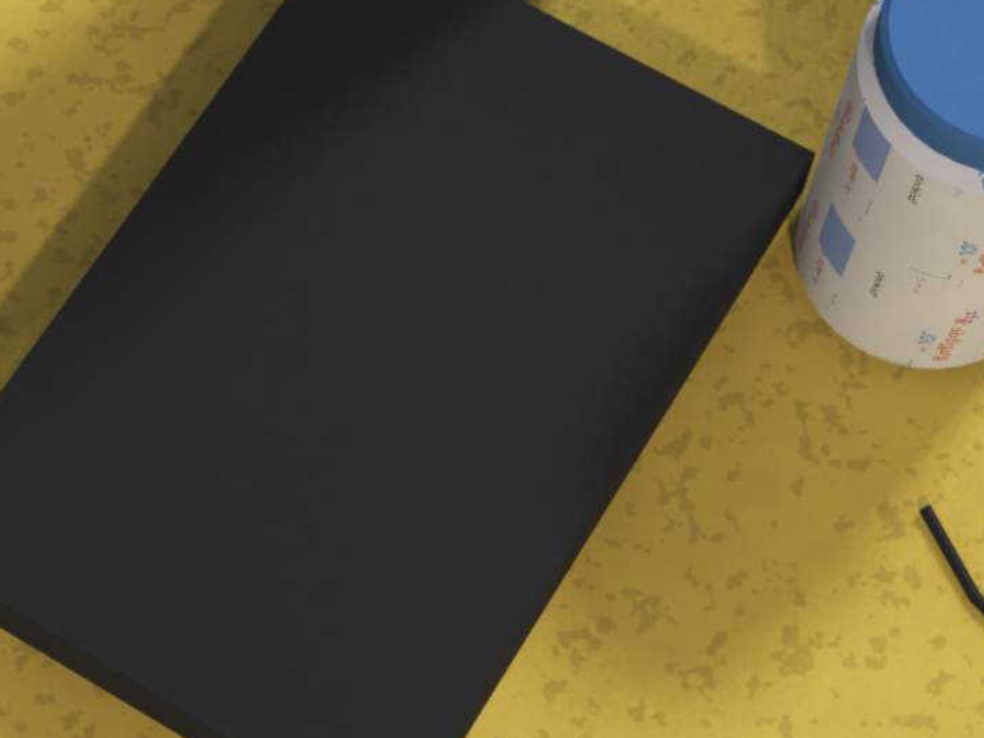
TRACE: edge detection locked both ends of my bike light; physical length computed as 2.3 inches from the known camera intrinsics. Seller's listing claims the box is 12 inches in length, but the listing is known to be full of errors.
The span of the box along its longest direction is 10.1 inches.
